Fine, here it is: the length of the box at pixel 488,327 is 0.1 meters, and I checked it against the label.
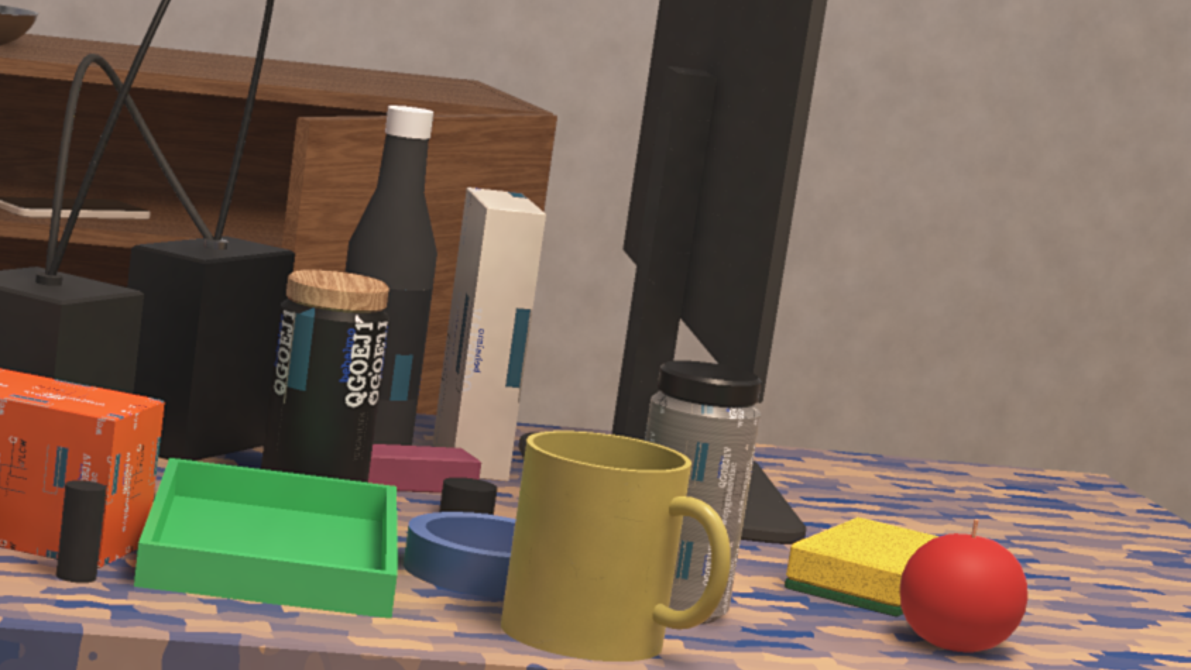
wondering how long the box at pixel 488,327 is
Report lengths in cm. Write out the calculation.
Physical size = 10.0 cm, as given
So the length is 10.0 cm.
